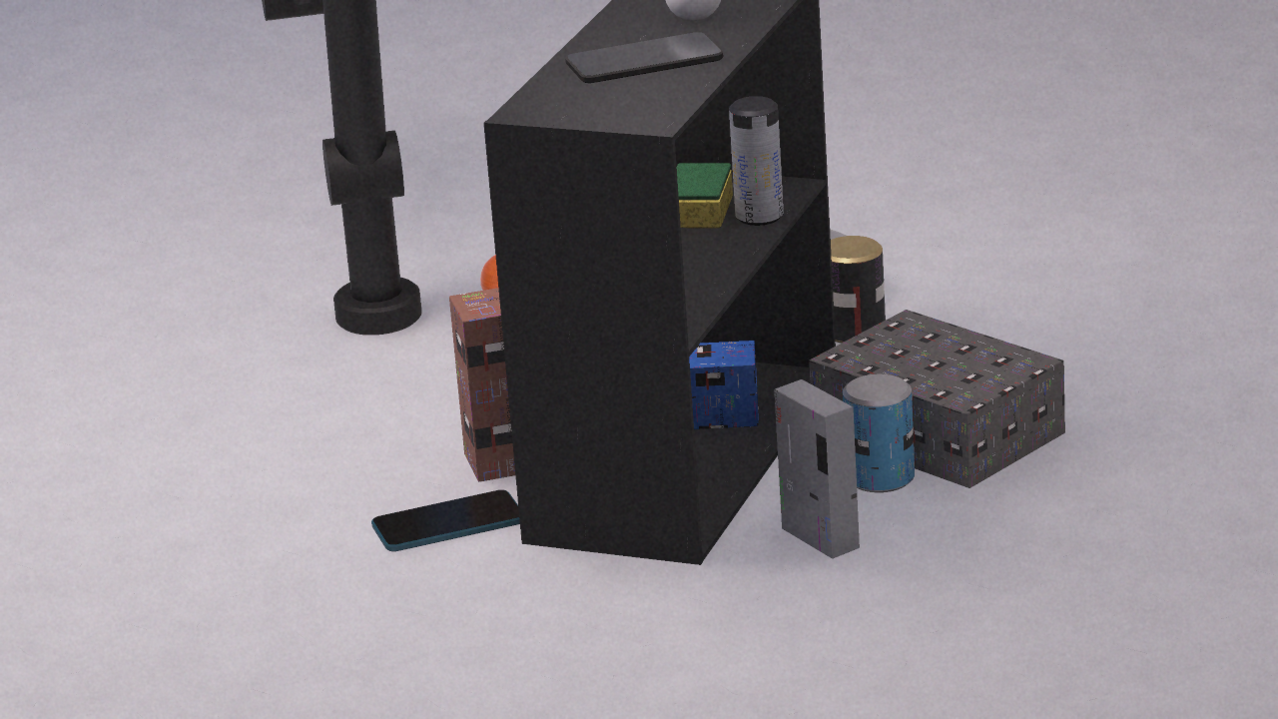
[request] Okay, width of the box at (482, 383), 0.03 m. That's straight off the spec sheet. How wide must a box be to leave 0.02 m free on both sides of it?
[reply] 0.07 m.
